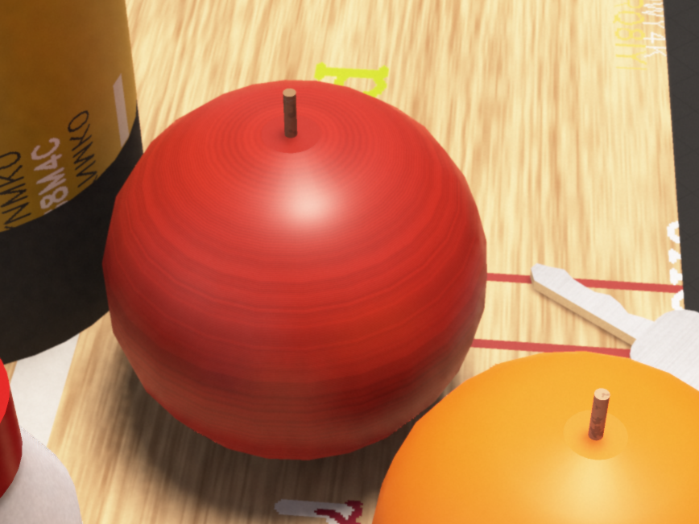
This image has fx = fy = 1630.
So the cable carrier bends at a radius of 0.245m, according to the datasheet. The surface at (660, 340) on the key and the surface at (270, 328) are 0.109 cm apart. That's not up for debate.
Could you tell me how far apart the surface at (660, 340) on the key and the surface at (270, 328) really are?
I think there's been a mix-up: it looks like 0.109m, not 0.109 cm.
